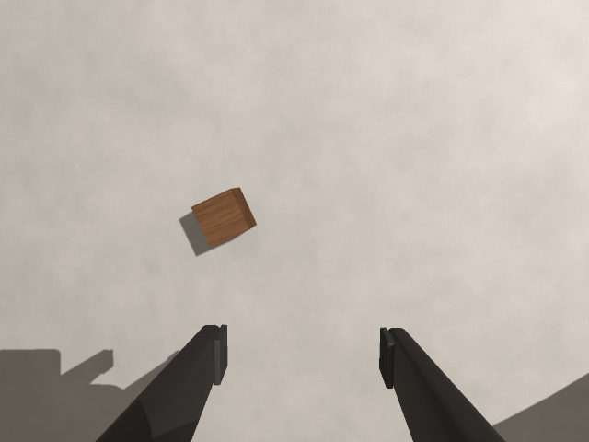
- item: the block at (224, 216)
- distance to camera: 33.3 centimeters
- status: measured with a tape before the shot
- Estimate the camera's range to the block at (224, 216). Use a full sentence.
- The scene depth at the block at (224, 216) is 33.3 centimeters.
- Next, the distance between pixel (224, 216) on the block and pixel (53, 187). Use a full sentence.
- As the crow flies, pixel (224, 216) on the block to pixel (53, 187) is 15.5 centimeters.
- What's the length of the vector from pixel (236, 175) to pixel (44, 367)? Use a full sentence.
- From pixel (236, 175) to pixel (44, 367) it is 23.6 centimeters.
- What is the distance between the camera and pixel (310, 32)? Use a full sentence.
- Measured from the camera, pixel (310, 32) is 34.6 centimeters away.
